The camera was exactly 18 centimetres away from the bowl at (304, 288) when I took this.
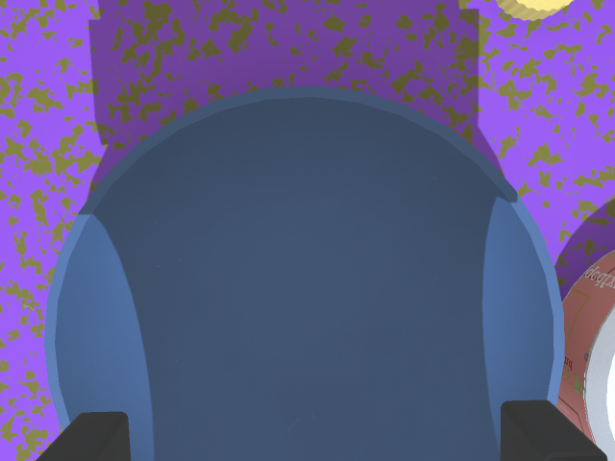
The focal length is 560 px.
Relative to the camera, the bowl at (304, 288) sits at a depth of 18 centimetres.
